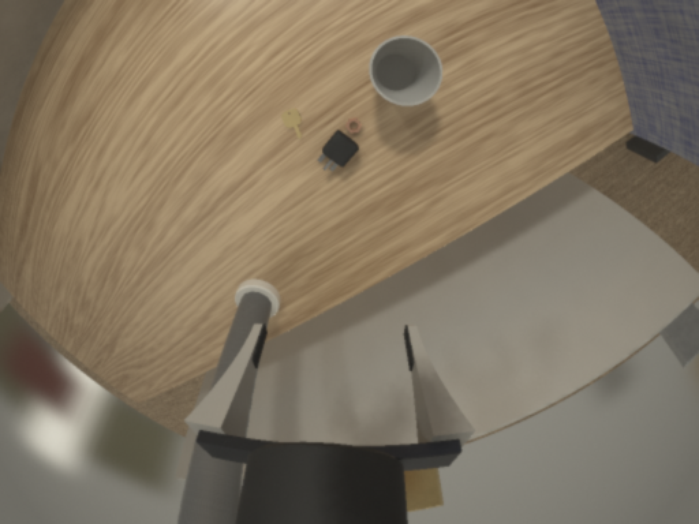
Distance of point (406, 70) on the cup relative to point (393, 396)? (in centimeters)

I get 66.3 centimeters.

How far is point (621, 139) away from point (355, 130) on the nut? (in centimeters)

They're about 194.9 centimeters apart.

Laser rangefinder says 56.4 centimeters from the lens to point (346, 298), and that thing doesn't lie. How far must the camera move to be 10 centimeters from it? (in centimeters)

That would be 46.4 centimeters.

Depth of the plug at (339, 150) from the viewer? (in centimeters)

Depth: 37.2 centimeters.

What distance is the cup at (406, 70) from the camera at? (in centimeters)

It's 33.2 centimeters away.

